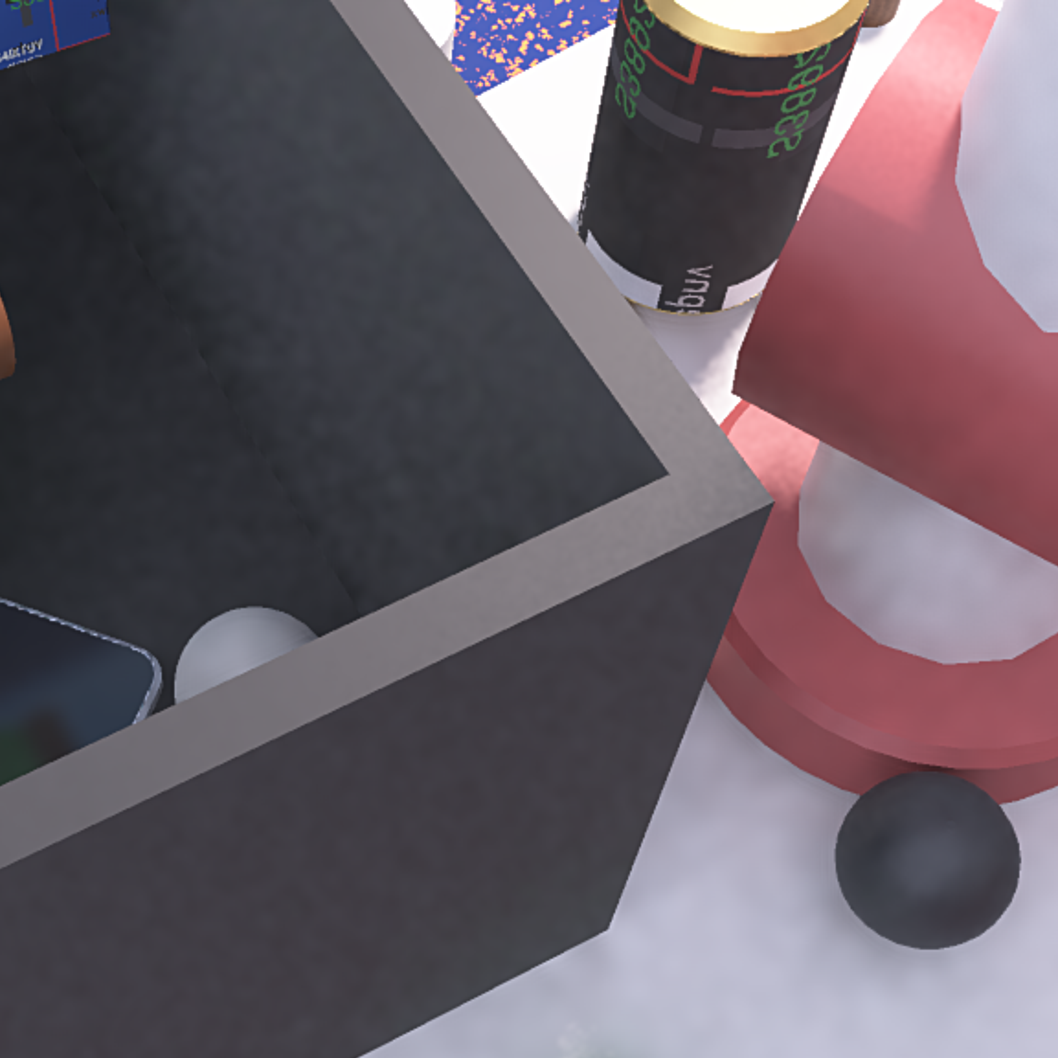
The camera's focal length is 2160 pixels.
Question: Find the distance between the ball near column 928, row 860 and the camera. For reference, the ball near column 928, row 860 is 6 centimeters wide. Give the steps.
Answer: Actual size ≈ 6.0 cm (as stated)
Edges: (836, 860), (1020, 860)
Size in the image = 1020 - 836 = 184 px
Depth = focal length * actual size / size in the image = 2160 * 6.0 / 184 = 70.4 cm
